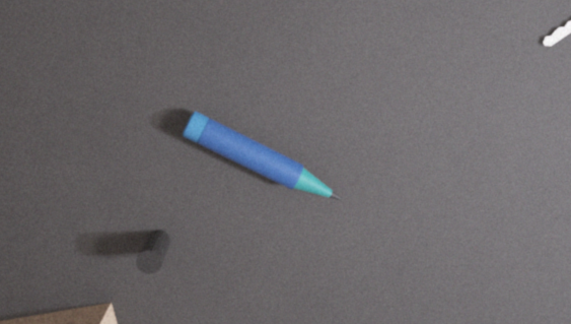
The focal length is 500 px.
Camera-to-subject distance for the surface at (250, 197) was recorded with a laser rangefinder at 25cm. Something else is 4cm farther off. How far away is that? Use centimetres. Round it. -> 29cm
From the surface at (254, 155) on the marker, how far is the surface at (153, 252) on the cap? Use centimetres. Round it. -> About 6cm
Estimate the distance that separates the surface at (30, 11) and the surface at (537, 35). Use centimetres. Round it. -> About 23cm
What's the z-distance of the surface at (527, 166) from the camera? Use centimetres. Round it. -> About 25cm
